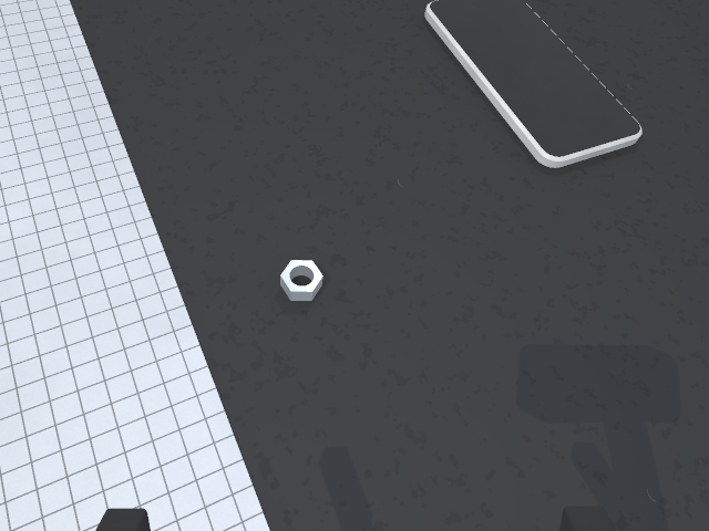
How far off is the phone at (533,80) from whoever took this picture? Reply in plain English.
The depth is 34 cm.
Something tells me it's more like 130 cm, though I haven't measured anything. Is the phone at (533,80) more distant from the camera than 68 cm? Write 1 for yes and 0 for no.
0
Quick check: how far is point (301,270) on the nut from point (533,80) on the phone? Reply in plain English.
About 19 cm apart.
